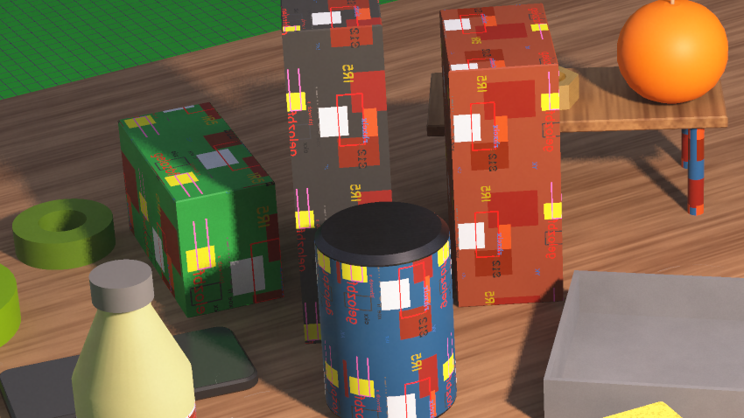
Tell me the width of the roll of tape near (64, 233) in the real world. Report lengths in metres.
Roughly 0.06 m
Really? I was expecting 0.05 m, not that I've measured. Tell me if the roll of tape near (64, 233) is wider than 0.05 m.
Yes
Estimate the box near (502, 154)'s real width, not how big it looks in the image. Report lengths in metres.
Roughly 0.07 m
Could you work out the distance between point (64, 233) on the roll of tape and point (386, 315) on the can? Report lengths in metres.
Roughly 0.32 m
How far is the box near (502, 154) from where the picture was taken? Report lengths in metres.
Roughly 1.42 m
